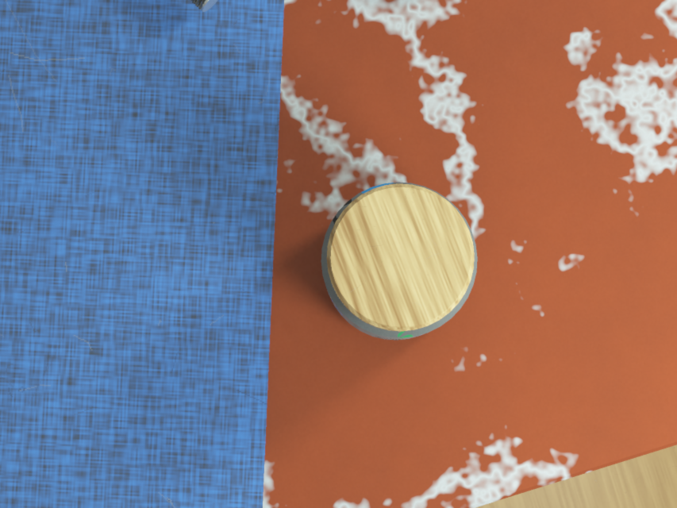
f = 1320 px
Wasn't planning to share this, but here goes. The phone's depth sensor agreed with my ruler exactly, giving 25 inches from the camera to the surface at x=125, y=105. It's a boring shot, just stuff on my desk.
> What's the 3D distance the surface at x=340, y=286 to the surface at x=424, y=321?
1.5 inches
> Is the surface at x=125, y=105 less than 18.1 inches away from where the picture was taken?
No
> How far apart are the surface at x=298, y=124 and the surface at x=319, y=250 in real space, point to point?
2.4 inches
